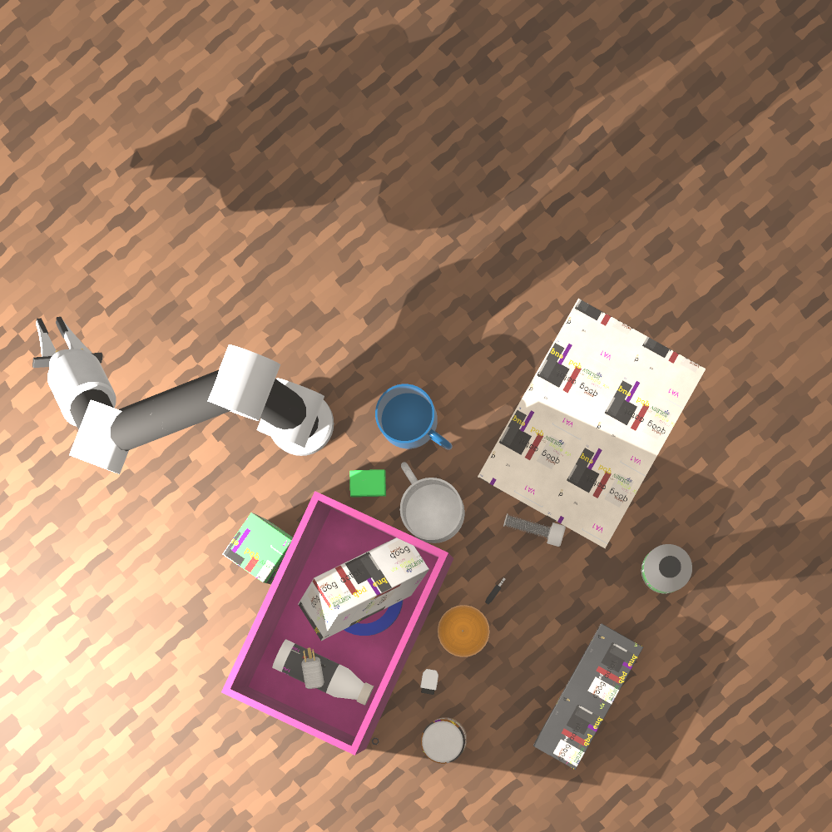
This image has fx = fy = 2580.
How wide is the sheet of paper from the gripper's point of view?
0.21 m
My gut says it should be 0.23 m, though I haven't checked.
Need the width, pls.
0.21 m
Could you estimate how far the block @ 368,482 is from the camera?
3.69 m
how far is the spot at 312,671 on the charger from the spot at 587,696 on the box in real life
0.39 m
